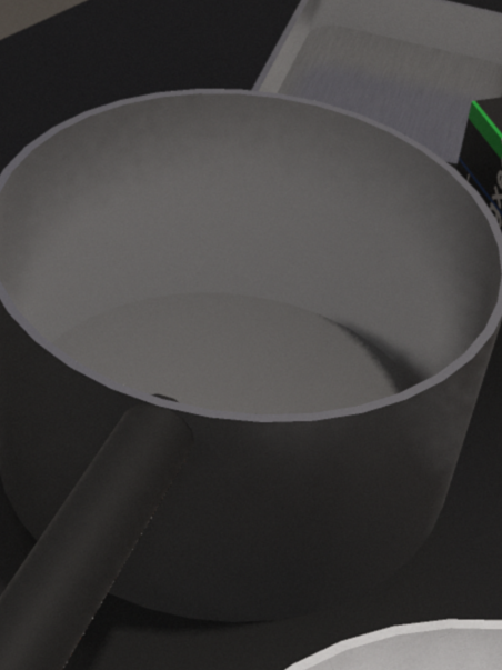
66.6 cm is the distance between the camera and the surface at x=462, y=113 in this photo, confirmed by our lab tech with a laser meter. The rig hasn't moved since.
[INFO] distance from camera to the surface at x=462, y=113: 66.6 cm
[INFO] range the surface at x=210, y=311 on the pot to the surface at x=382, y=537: 13.6 cm
